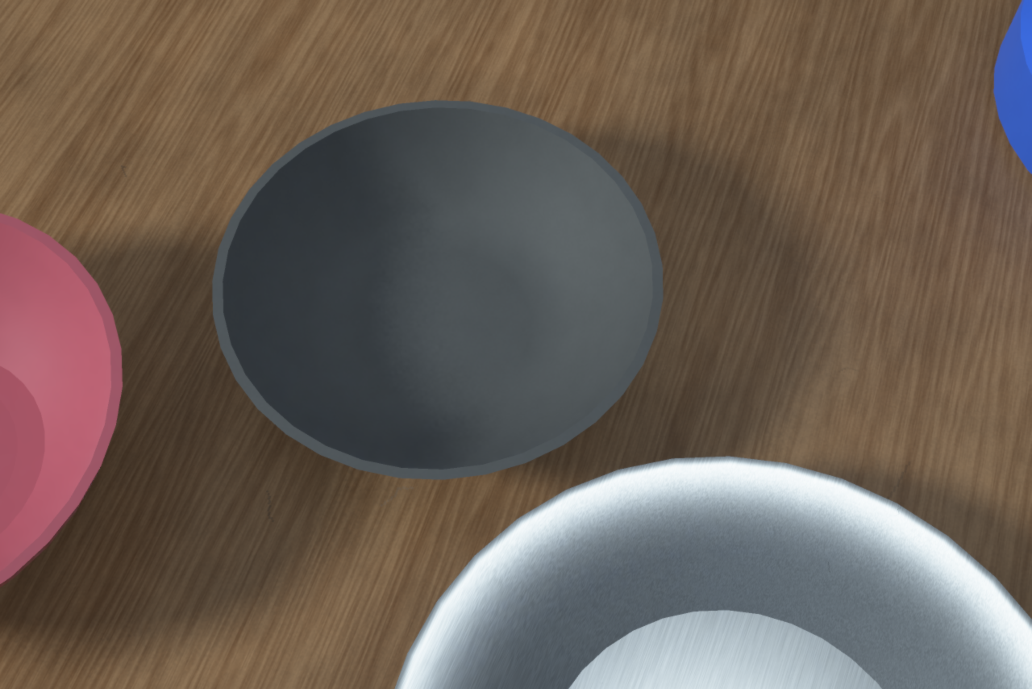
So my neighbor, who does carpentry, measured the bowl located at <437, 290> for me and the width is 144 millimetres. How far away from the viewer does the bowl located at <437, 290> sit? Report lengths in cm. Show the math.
Real size ~ 14.4 cm (as stated)
Edge pixels: (212, 290), (662, 290)
Size in pixels = 662 - 212 = 450 px
Focal length ~ 1290 px
Depth = focal length * real size / size in pixels = 1290 * 14.4 / 450 = 41.3 cm
